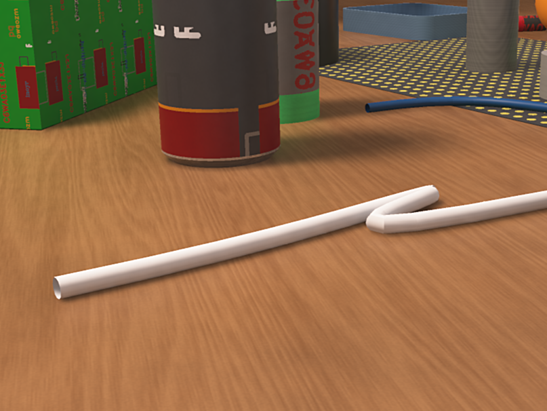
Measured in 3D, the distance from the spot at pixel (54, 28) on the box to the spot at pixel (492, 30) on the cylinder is 0.293 m.
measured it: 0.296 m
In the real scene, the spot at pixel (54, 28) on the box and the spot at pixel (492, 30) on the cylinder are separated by 0.296 m, point to point.
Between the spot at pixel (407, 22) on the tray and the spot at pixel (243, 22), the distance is 0.481 m.
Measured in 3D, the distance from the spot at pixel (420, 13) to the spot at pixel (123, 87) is 0.466 m.
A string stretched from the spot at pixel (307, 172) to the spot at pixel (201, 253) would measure 0.124 m.
